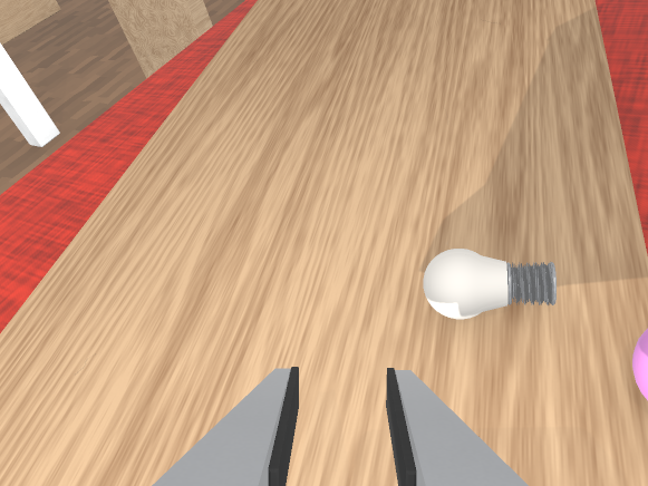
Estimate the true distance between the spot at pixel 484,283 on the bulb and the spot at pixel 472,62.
17.3 centimetres
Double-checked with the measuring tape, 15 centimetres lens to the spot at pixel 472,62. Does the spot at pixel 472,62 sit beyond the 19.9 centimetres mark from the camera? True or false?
false
